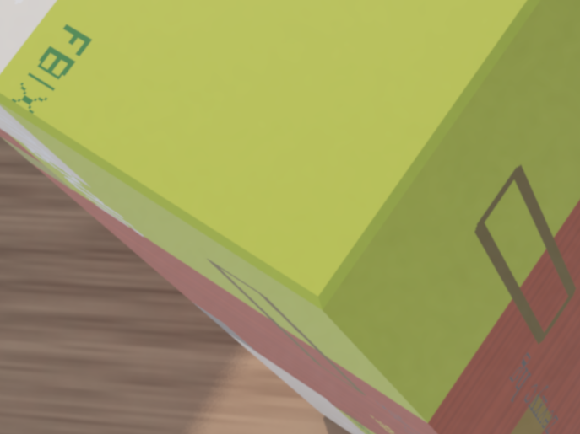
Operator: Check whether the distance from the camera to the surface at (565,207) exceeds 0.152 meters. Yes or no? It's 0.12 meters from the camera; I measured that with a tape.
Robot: No
